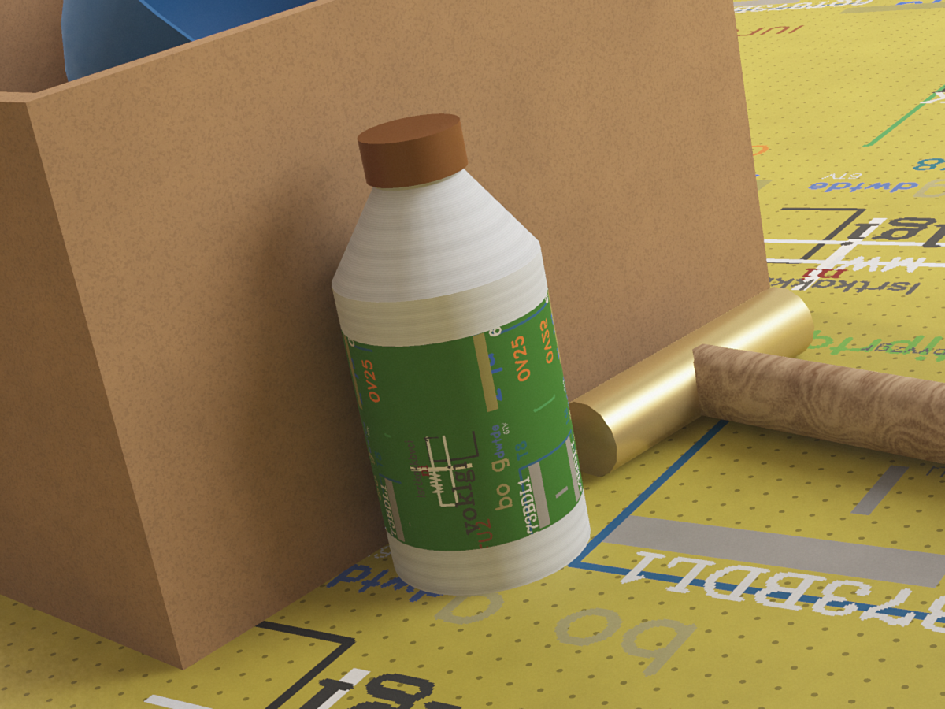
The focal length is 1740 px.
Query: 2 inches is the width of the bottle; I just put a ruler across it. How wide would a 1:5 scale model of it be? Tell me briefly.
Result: Going by the figure you gave, it's 0.4 inches.
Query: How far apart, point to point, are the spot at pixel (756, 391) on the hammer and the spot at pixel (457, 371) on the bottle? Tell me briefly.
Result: 4.2 inches
